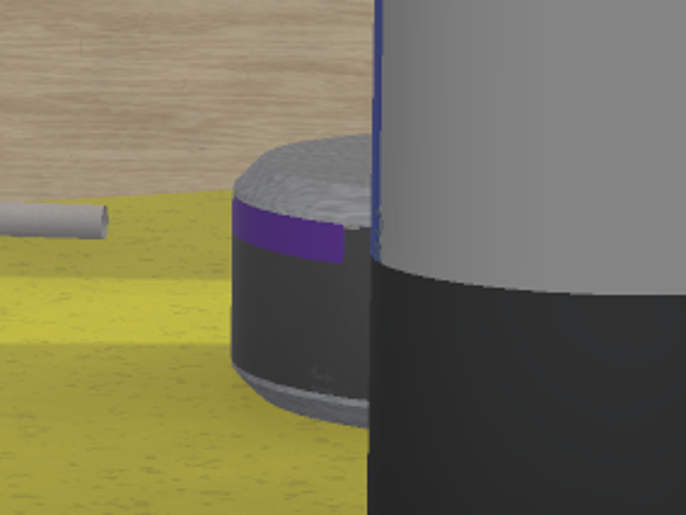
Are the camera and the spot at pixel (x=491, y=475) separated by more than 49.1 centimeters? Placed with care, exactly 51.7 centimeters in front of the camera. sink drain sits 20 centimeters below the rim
Yes
